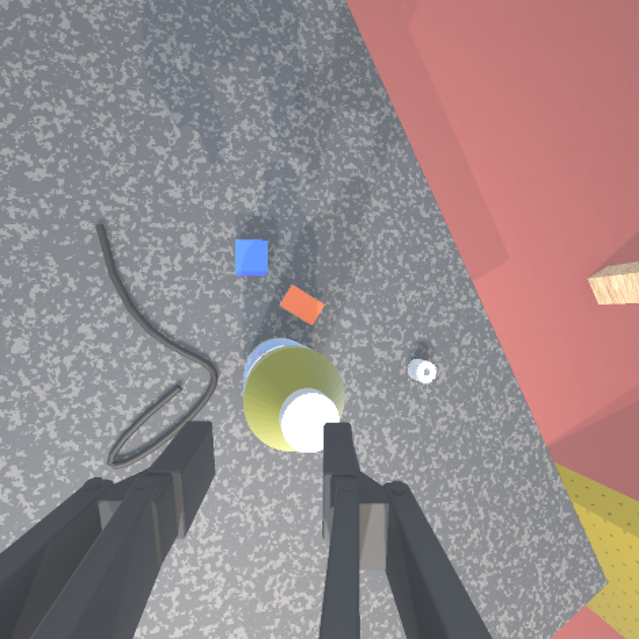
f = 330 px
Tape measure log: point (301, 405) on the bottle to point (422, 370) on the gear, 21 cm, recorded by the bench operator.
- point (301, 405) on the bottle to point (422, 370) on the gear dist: 21 cm
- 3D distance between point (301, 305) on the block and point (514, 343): 128.9 cm
